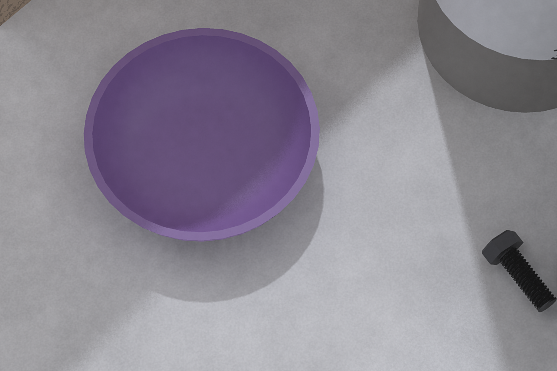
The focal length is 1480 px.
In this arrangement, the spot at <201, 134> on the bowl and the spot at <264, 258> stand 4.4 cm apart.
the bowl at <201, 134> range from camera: 45.5 cm
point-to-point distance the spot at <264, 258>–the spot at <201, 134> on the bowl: 4.4 cm
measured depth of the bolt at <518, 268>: 43.1 cm
